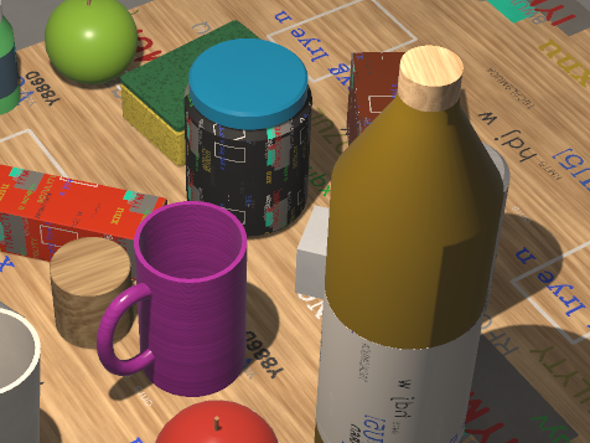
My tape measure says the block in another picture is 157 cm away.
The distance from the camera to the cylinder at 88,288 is 101 cm.
